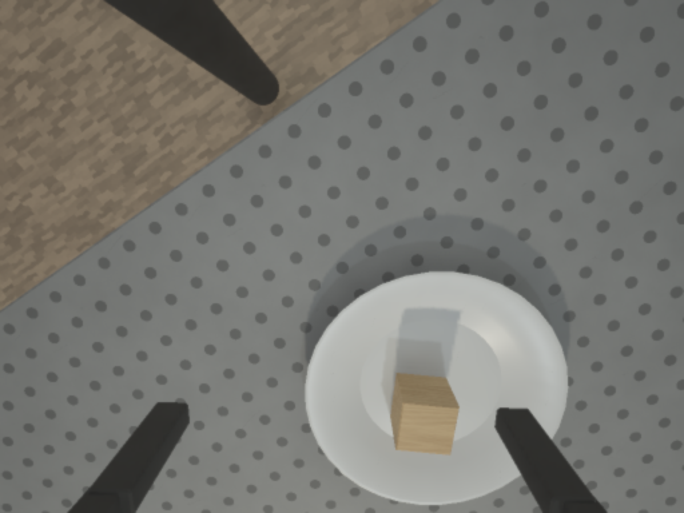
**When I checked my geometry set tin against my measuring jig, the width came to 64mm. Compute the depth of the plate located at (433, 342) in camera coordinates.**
300mm.

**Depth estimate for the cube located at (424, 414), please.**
270mm.

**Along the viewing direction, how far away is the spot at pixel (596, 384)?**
310mm.

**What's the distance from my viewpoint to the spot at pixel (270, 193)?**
280mm.

